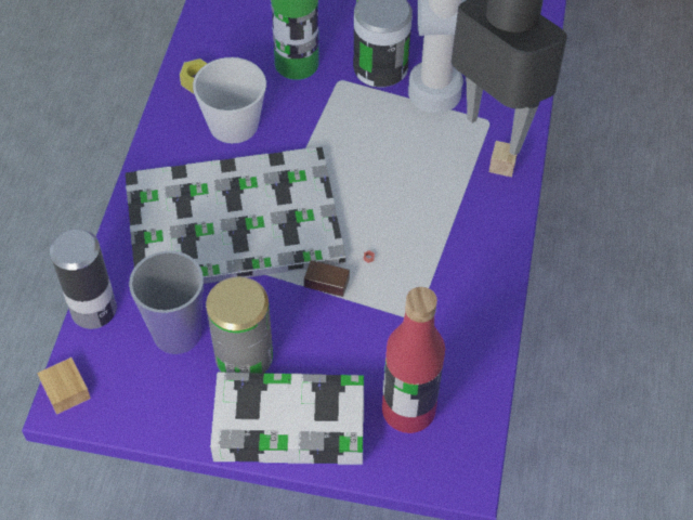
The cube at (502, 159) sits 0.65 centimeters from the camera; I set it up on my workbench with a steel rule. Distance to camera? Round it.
That 0.65 centimeters doesn't fit this picture. I'd estimate 151 centimeters.
